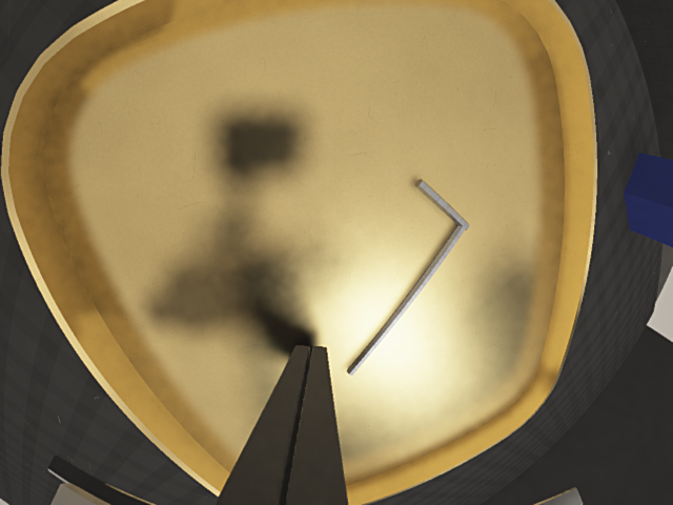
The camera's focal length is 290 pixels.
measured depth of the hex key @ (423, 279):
3.9 in
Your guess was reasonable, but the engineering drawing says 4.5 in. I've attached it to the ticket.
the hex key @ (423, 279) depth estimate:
4.5 in
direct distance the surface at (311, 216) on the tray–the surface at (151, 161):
2.2 in
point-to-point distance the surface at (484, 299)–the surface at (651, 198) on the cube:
6.9 in
